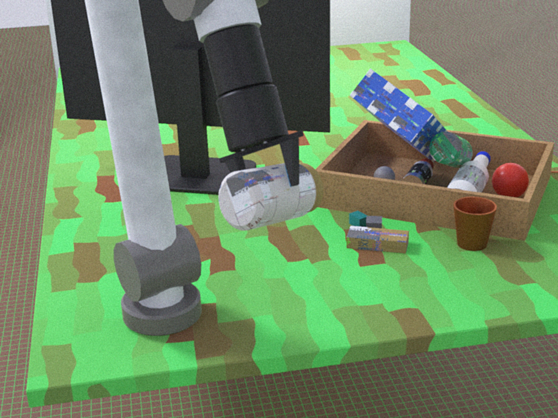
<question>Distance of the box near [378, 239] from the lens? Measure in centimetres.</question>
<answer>Approximately 152cm.</answer>
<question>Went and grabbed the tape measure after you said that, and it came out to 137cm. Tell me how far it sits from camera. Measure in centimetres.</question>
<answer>137cm.</answer>
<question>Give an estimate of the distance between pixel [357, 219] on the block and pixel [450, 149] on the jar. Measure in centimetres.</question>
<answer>Approximately 20cm.</answer>
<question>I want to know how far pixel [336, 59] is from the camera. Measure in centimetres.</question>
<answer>Approximately 235cm.</answer>
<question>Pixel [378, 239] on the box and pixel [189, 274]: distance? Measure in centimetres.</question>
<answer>Approximately 34cm.</answer>
